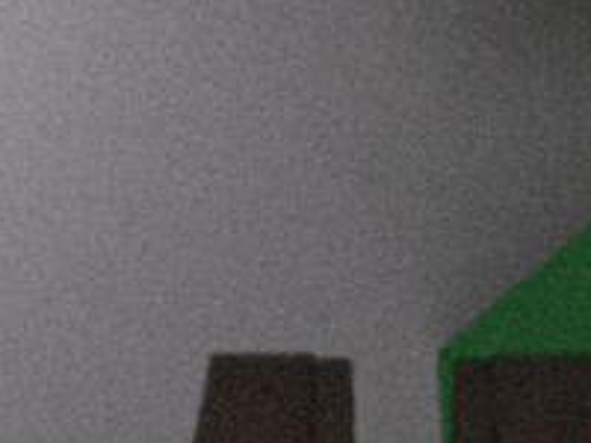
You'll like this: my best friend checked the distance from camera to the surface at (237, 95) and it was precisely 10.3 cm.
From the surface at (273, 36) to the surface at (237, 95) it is 0.5 cm.
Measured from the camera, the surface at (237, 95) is 10.3 cm away.
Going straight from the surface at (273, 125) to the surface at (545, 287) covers 2.2 cm.
